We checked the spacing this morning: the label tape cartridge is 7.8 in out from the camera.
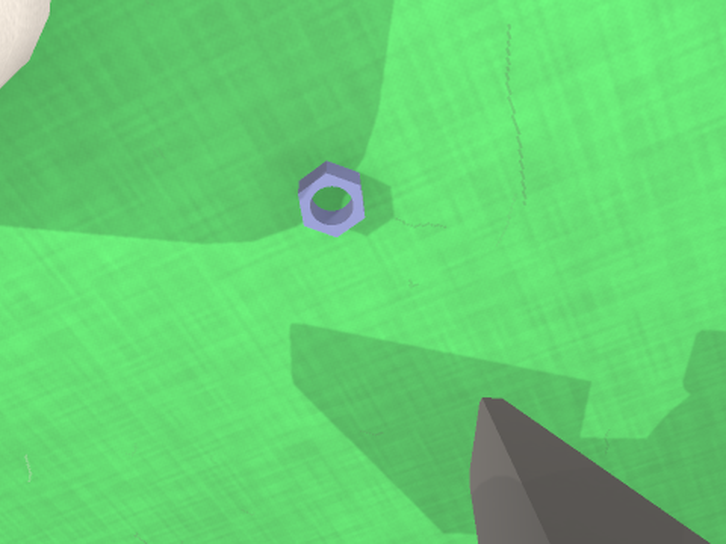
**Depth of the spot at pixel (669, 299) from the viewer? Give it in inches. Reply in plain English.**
It's about 7.1 in away.

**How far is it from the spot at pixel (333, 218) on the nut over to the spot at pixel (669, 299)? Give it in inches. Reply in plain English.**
My estimate is 3.2 in.

